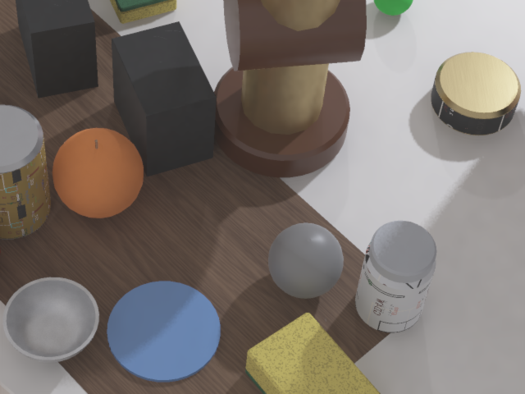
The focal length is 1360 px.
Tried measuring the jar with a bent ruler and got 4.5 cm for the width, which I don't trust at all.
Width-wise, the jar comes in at 5.9 cm.
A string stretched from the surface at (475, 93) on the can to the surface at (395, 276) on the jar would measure 27.5 cm.
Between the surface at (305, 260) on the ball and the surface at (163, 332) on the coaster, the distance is 13.9 cm.
